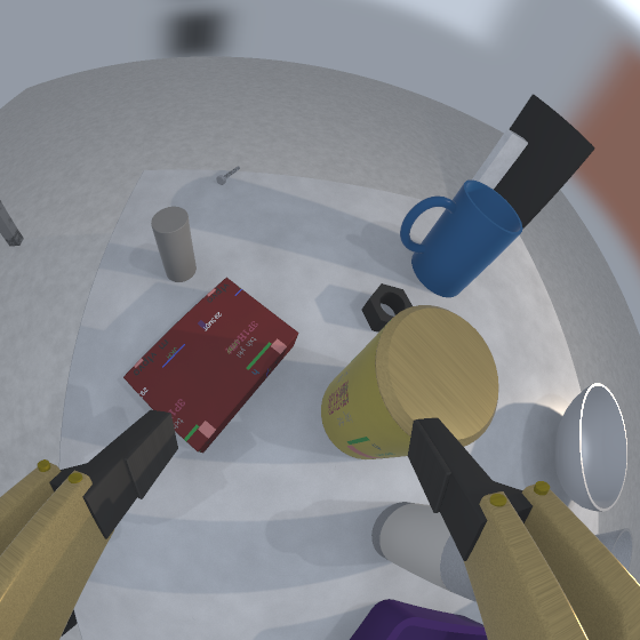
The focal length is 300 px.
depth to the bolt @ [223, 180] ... 0.296 m
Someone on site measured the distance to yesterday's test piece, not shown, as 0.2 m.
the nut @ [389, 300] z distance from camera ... 0.269 m
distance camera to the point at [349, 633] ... 0.132 m
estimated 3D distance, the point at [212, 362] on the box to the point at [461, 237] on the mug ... 0.228 m
